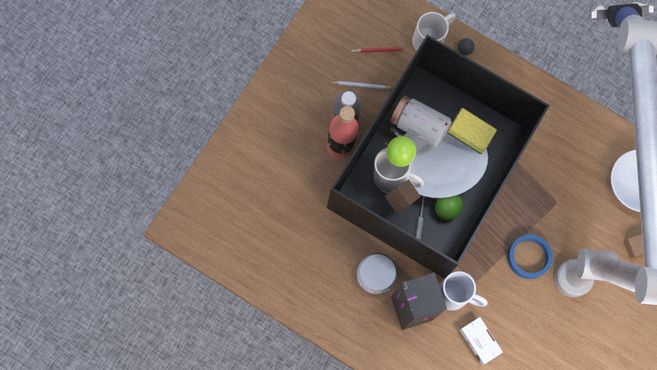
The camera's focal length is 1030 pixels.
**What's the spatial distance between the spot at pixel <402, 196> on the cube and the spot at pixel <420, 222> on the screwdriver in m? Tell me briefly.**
Roughly 0.14 m in a straight line.

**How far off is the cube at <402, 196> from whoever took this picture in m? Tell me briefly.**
2.14 m or so.

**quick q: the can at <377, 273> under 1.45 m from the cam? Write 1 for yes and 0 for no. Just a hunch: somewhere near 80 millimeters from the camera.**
0

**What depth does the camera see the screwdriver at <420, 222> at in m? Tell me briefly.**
2.25 m from the camera.

